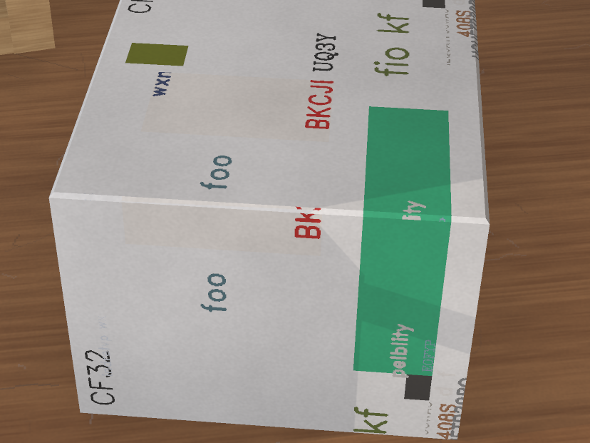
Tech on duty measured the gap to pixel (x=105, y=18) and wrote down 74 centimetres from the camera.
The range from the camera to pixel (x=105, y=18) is 74 centimetres.
